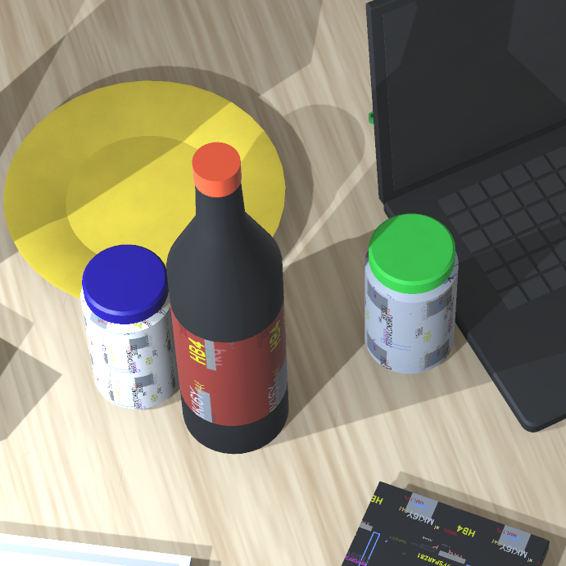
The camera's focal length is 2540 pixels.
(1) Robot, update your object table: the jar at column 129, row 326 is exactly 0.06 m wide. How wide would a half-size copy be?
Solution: 0.03 m
